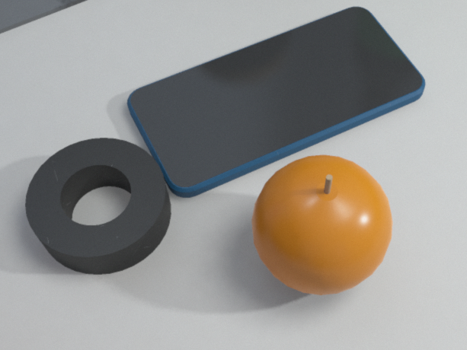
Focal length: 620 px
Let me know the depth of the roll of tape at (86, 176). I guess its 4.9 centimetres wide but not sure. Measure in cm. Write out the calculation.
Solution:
Actual size ≈ 6.1 cm
Edge pixels: (32, 228), (165, 184)
Apparent size = √((165 − 32)² + (228 − 184)²) = 140 px
Depth = focal length × actual size / apparent size = 620 × 6.1 / 140 = 27.0 cm
